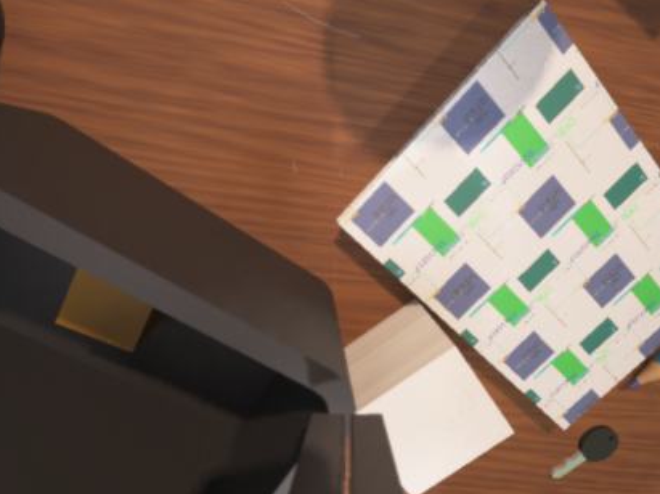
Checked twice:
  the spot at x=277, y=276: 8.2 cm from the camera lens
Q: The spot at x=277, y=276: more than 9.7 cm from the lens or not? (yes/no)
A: no
